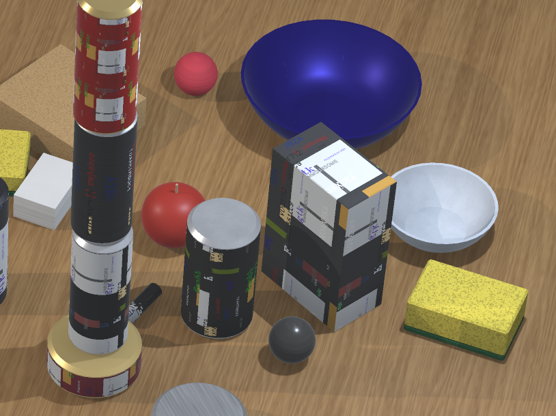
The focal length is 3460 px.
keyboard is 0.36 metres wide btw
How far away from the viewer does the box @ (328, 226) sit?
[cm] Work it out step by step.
True size: about 17.3 cm
Opposite edges: (315, 316), (338, 136)
Apparent size = sqrt((338 - 315)^2 + (316 - 136)^2) = 181 px
Depth = focal length * true size / apparent size = 3460 * 17.3 / 181 = 330.7 cm
